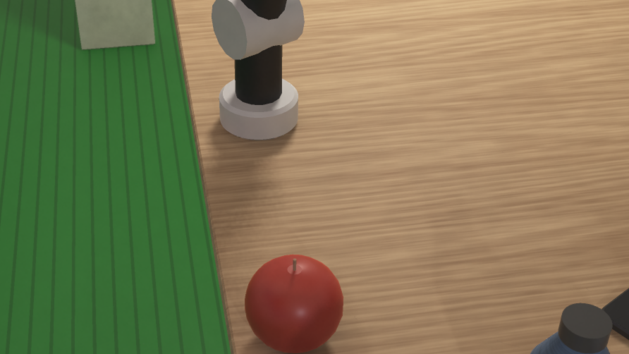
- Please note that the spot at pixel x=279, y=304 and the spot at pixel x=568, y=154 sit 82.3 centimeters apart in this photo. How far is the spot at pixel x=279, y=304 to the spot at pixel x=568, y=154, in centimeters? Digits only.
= 82.3
